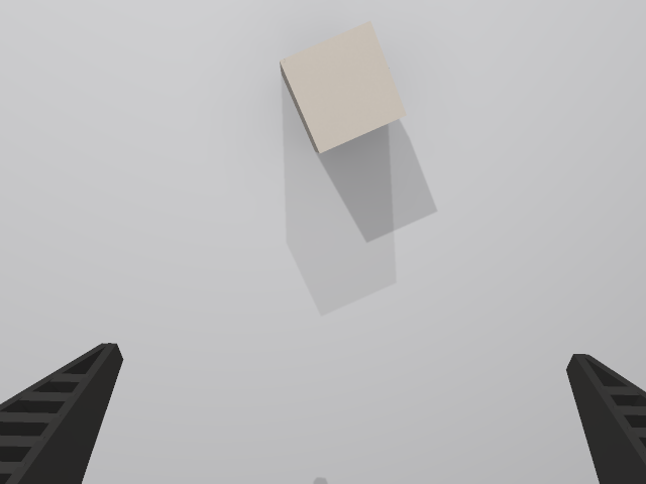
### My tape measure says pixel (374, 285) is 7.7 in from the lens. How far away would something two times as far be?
15.4 in

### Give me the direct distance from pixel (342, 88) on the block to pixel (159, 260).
3.7 in

